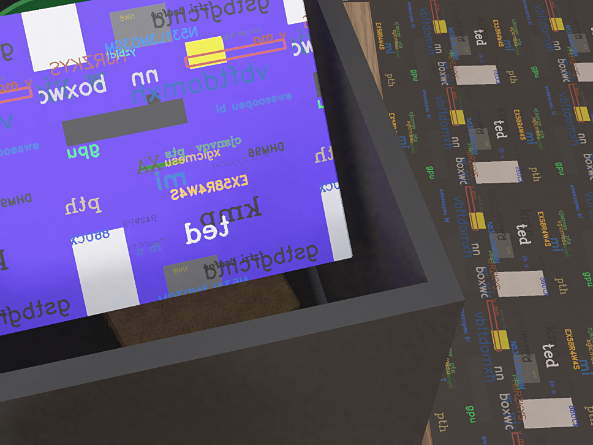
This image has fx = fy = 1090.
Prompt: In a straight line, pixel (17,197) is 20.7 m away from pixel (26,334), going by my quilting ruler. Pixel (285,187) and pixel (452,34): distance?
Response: 172cm

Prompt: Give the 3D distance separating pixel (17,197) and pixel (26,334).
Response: Roughly 20.7cm. The 20.7 m figure must have the wrong number or unit.

